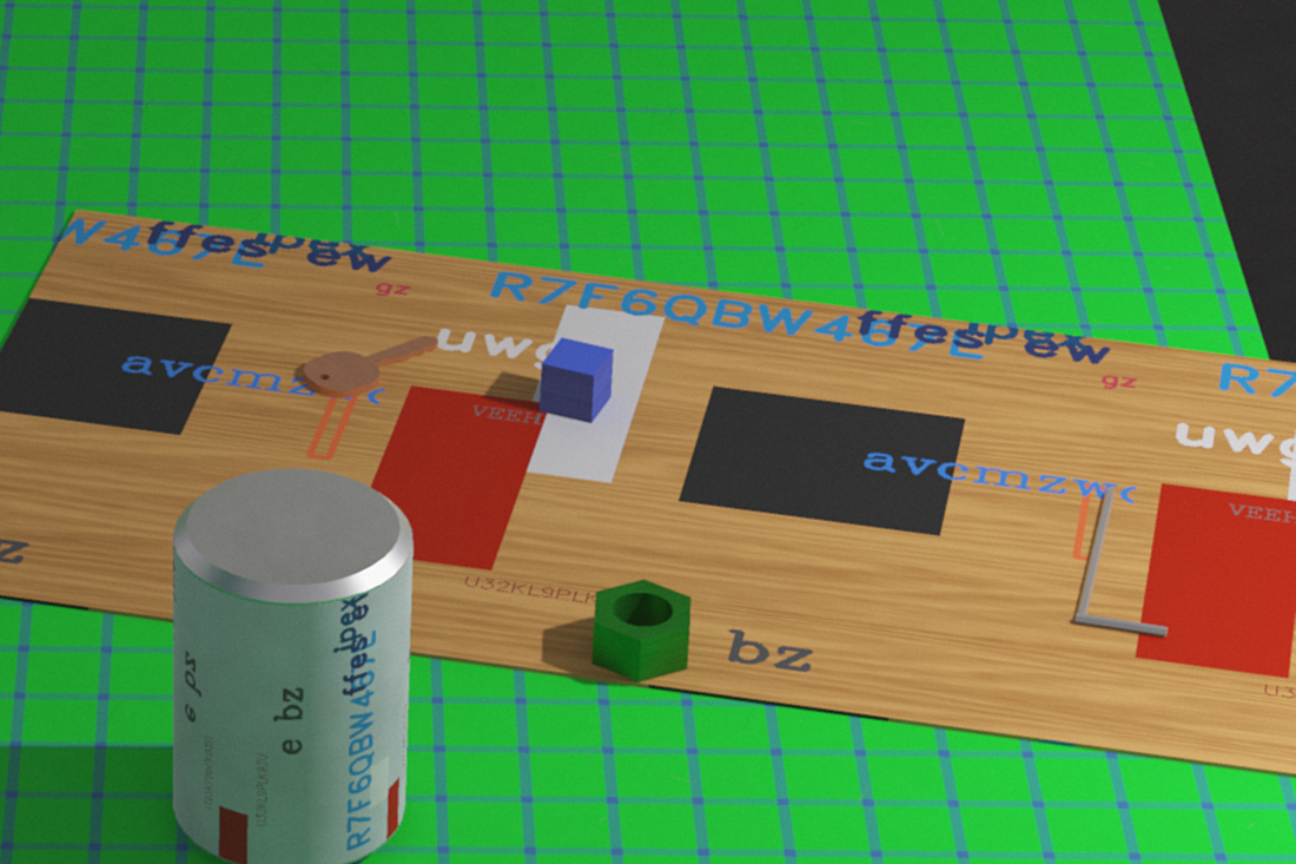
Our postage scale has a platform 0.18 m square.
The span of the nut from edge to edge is 0.03 m.
